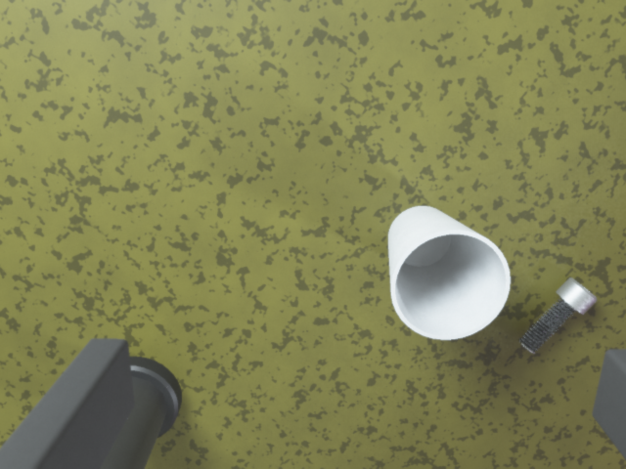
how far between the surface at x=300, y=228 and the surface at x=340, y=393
18.3cm or so.

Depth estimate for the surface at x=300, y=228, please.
49.1cm from the camera.

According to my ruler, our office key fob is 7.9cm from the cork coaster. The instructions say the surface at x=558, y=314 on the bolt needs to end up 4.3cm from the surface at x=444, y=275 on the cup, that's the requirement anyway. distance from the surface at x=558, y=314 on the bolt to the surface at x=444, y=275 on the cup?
Roughly 12.2cm.

